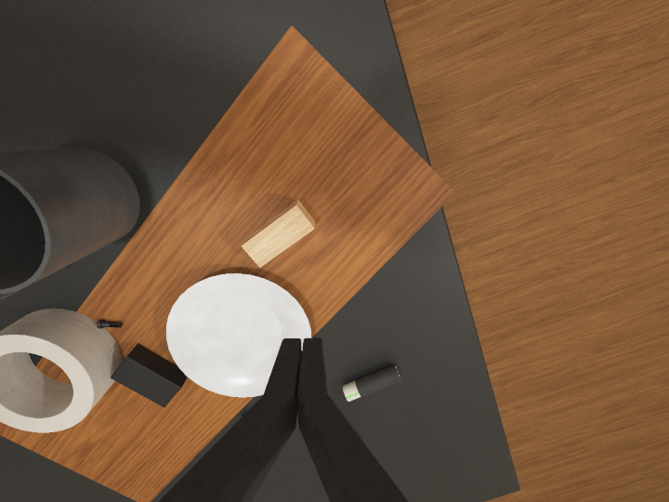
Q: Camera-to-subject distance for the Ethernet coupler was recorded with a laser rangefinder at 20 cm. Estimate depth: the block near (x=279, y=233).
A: approximately 29.8 cm
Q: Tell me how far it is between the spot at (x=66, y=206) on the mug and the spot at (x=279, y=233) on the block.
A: approximately 15 cm
